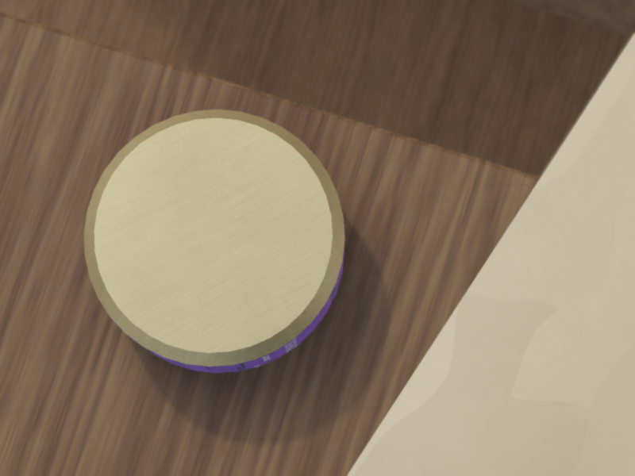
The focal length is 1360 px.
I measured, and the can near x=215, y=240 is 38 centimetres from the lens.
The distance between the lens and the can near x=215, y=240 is 38 centimetres.
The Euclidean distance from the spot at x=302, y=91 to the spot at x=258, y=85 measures 3.6 centimetres.
